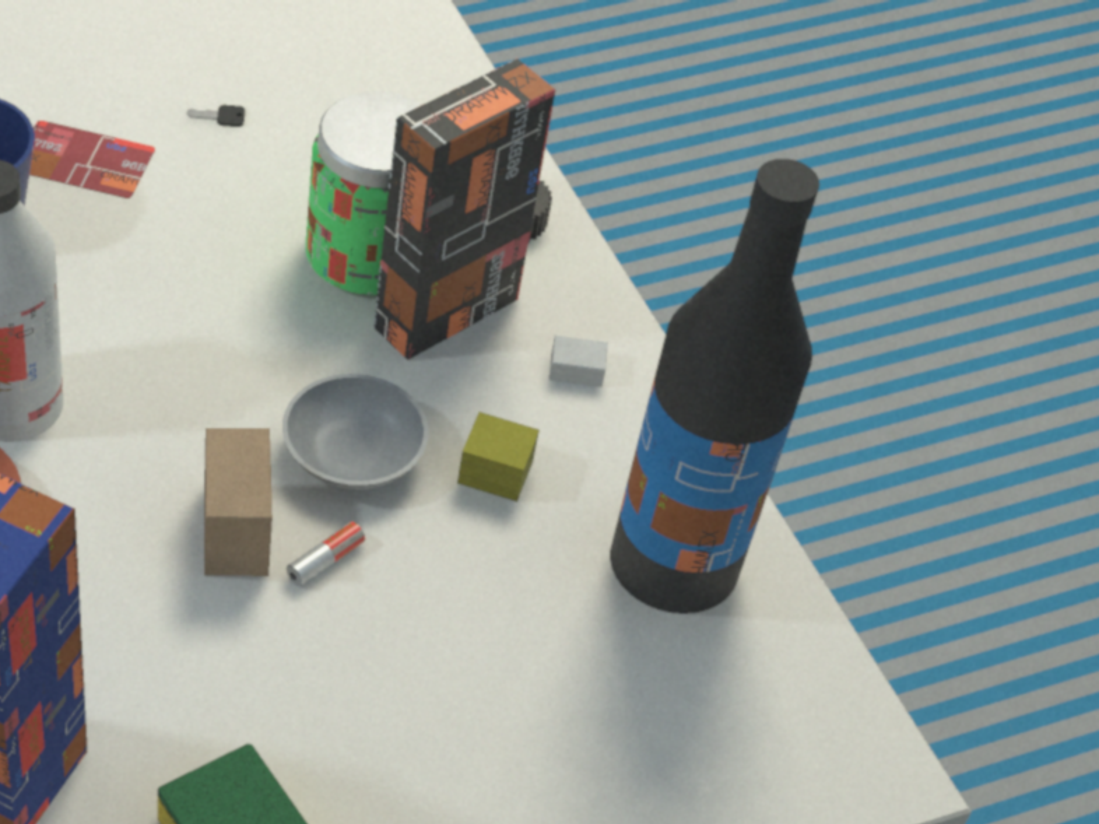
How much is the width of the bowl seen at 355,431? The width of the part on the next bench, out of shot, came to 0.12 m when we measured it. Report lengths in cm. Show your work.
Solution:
Depth ≈ 132.0 cm
Edge pixels: (283, 431), (427, 431)
Size in pixels = 427 - 283 = 144 px
Focal length ≈ 2190 px
Real size = depth × size in pixels / focal length = 132.0 × 144 / 2190 = 8.7 cm
